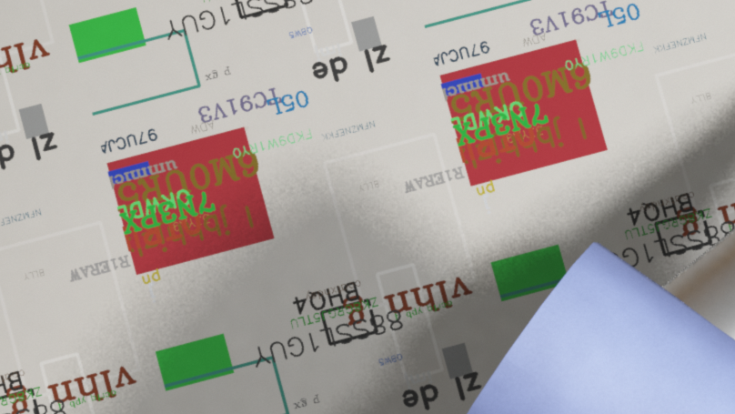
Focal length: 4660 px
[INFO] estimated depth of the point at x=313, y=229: 2.15 meters.
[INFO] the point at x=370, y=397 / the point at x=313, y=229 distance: 0.08 meters.
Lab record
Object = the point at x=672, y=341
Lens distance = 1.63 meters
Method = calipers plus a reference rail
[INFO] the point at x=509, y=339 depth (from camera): 2.14 meters.
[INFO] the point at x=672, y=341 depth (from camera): 1.63 meters.
